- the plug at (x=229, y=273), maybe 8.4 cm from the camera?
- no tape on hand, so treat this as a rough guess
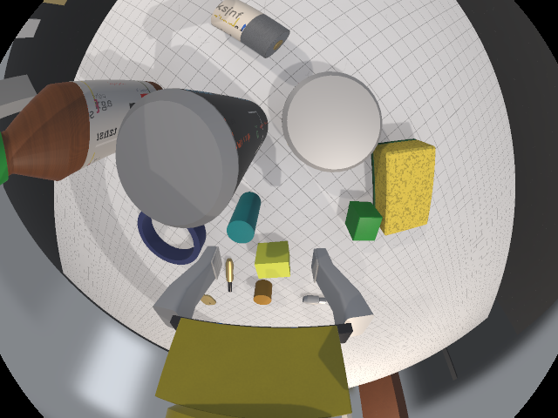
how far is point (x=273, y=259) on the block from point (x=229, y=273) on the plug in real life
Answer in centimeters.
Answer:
8.4
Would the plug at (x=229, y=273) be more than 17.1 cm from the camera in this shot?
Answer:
Yes
